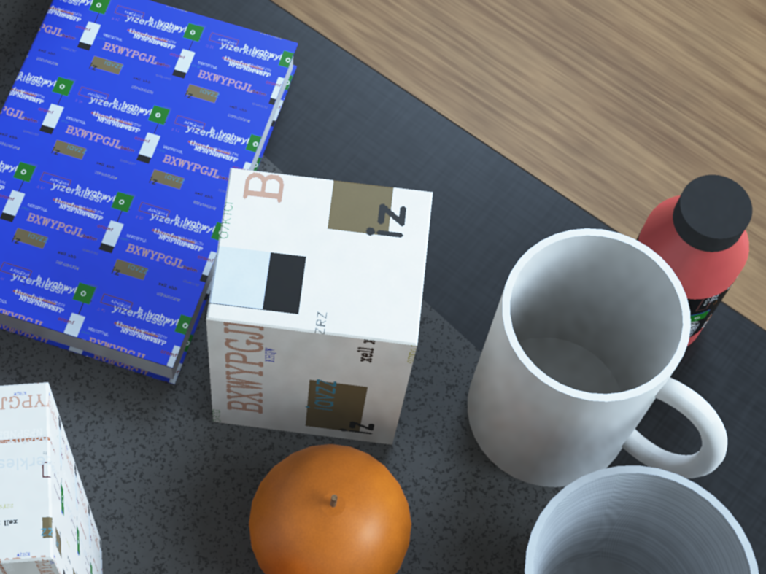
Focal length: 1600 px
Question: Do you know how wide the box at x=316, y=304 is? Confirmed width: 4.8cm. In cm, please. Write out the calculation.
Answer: Actual size = 4.8 cm (given)
No estimate is needed, so the answer is 4.8 cm.
